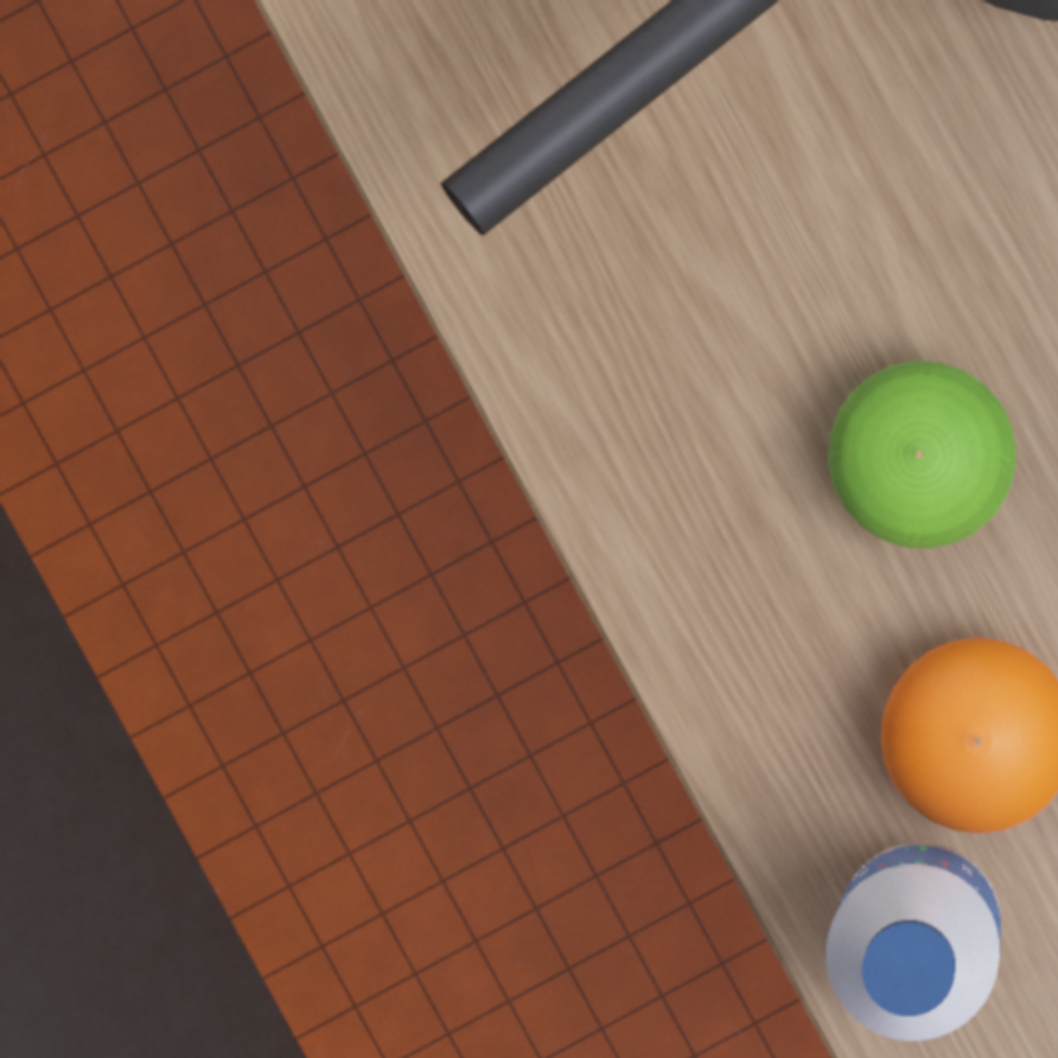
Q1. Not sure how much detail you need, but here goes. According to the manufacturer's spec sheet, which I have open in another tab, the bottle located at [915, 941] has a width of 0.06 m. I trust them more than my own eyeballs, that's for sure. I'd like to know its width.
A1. 0.06 m

